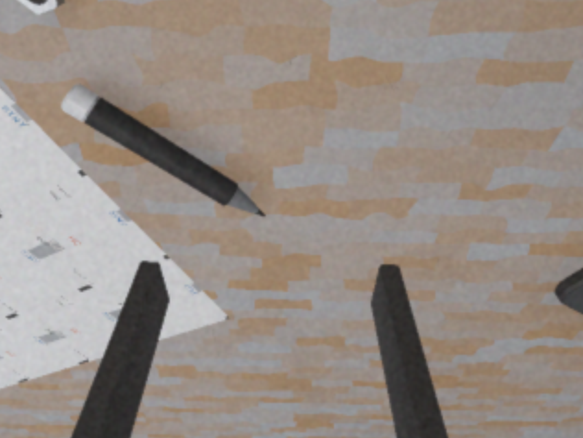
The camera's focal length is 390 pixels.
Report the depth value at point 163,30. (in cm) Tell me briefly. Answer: Approximately 13.4 cm.
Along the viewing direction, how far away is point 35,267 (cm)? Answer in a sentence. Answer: I'd say 21.7 cm.
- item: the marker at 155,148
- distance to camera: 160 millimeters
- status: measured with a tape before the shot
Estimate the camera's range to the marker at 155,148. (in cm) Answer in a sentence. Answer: The camera is 16 cm from the marker at 155,148.
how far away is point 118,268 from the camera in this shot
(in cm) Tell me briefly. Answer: Depth: 22.6 cm.
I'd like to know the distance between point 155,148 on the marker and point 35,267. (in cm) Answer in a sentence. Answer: It comes to 12.5 cm.
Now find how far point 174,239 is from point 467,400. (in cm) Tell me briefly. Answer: Straight line: 28 cm.
